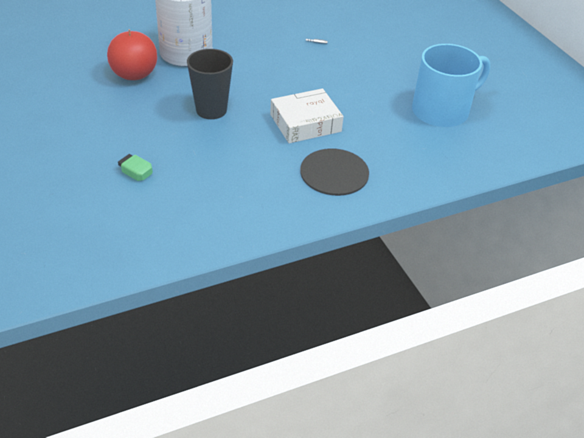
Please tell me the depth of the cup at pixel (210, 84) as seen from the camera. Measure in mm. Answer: 1037 mm
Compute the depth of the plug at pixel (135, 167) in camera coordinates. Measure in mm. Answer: 982 mm
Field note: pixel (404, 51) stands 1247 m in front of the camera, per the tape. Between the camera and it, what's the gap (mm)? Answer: Roughly 1247 mm. The 1247 m figure must have the wrong number or unit.
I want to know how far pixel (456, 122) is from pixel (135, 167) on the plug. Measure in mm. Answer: 469 mm
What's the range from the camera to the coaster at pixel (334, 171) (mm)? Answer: 1013 mm
